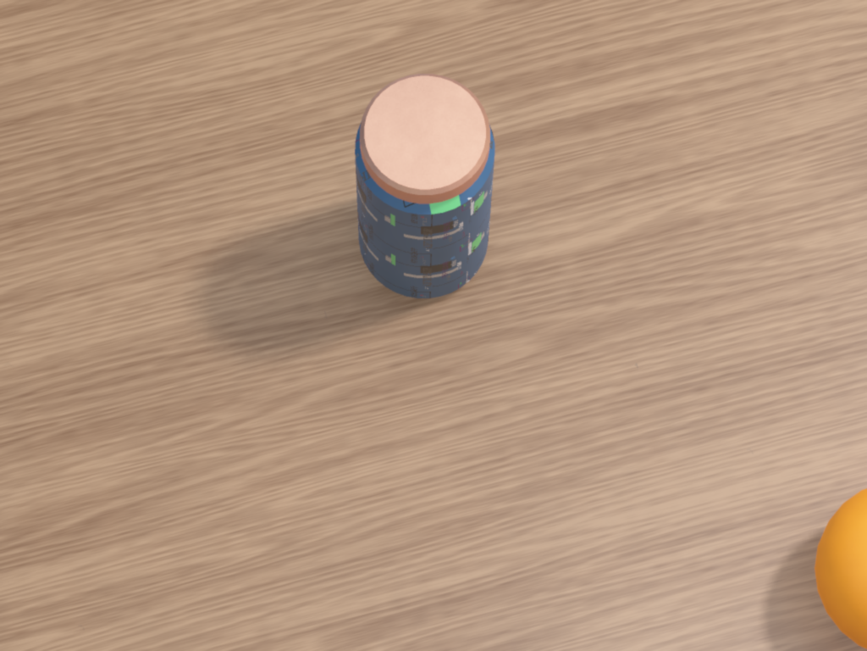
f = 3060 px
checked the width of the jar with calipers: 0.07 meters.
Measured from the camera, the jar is 1.54 meters away.
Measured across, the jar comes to 0.07 meters.
